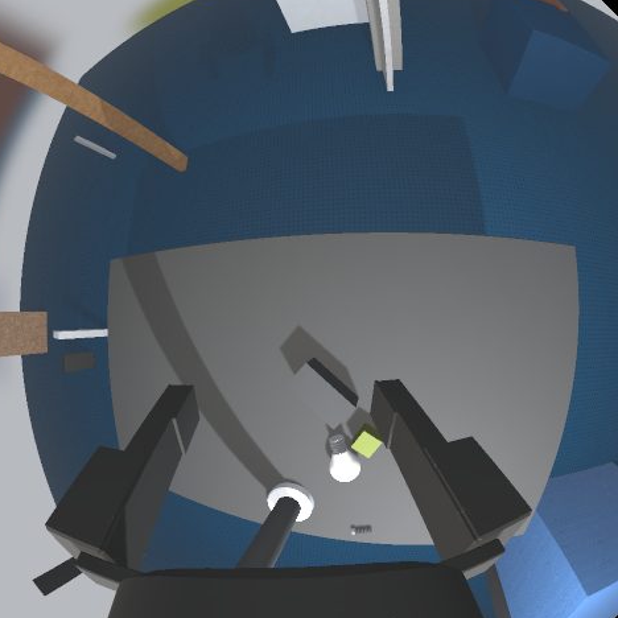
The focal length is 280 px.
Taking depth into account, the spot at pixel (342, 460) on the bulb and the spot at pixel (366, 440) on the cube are 5 cm apart.
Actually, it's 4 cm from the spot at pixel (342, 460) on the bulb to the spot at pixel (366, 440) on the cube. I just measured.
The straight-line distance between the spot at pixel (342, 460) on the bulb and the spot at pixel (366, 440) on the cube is 4 cm.
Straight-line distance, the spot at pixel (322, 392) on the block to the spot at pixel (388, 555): 131 cm.
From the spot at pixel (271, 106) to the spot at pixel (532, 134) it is 129 cm.
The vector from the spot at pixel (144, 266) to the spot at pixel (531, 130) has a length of 160 cm.
